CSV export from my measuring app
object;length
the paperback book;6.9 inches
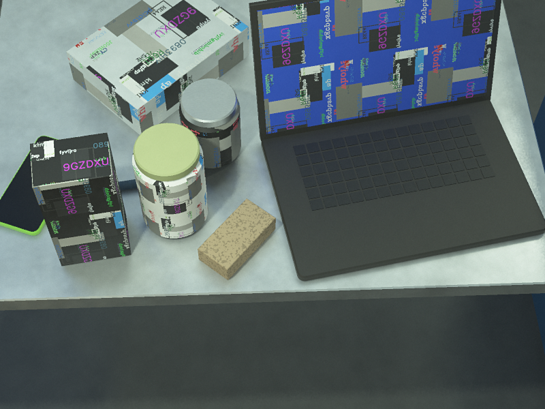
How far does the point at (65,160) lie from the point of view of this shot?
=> 42.7 inches.
